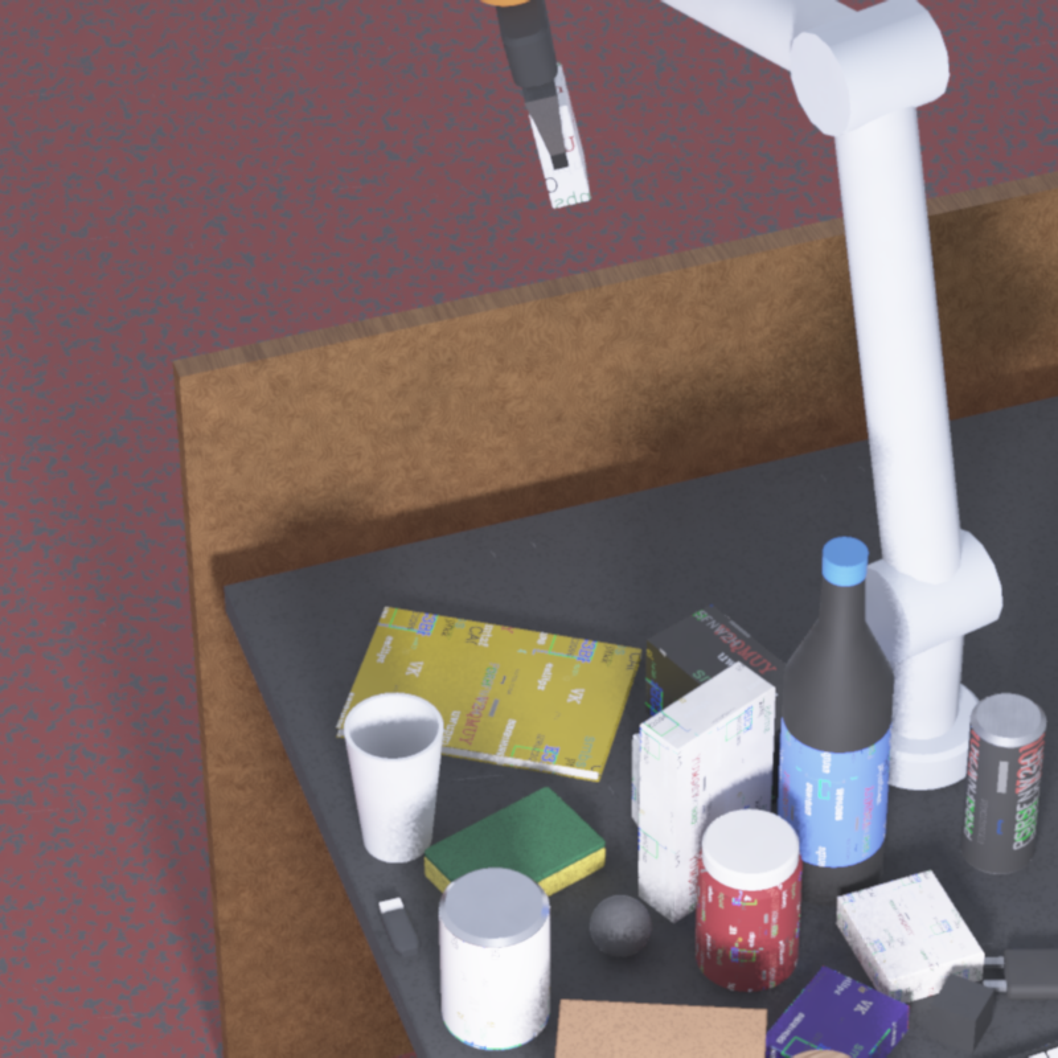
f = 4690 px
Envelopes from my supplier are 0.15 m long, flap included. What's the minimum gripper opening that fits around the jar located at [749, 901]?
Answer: 0.07 m
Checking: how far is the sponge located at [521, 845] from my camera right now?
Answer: 3.32 m
